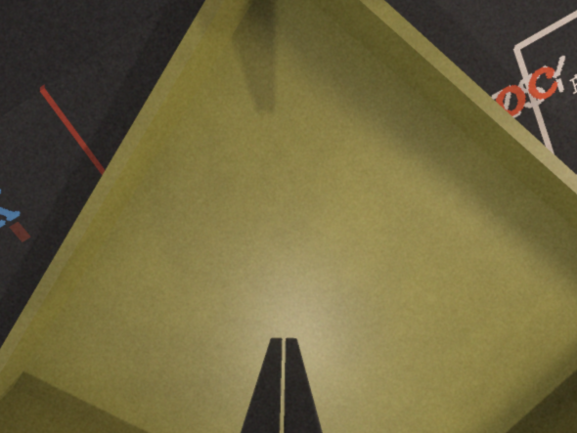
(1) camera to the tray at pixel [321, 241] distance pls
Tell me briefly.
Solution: Estimated at 18.5 centimeters.
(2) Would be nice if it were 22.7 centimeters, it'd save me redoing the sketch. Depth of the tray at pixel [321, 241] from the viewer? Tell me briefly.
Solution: It's about 18.5 centimeters away.
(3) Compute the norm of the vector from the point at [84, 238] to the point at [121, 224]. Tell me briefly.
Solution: That's roughly 3.4 centimeters.
